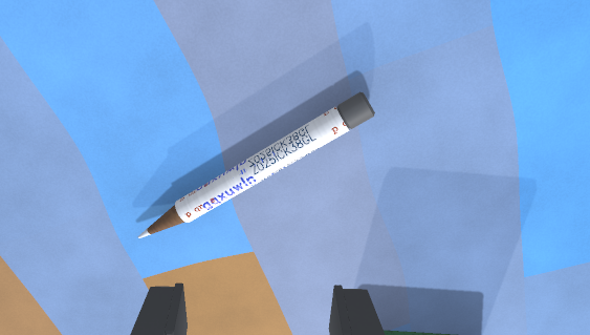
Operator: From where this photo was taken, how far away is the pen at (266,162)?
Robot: 0.187 metres
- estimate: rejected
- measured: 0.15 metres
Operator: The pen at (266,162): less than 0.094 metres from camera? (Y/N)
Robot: N
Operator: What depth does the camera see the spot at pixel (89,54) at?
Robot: 0.136 metres
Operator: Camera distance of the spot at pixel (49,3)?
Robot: 0.128 metres
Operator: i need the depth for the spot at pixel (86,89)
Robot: 0.141 metres
